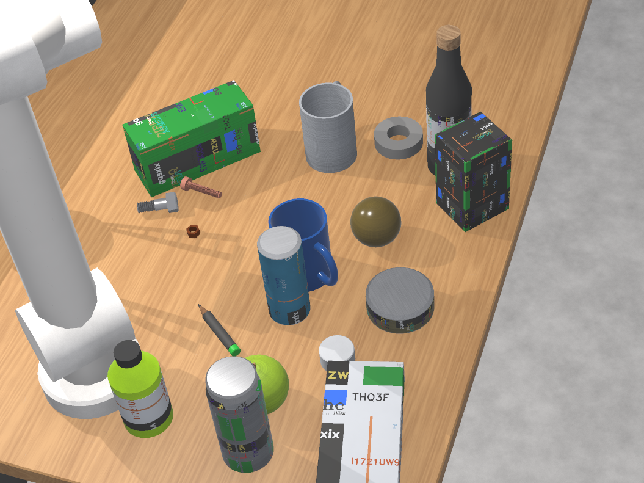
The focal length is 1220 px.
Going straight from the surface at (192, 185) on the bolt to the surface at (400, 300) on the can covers 1.2 ft.
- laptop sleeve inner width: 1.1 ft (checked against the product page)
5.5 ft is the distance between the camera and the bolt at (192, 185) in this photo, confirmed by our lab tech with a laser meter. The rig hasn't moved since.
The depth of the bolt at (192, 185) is 5.5 ft.
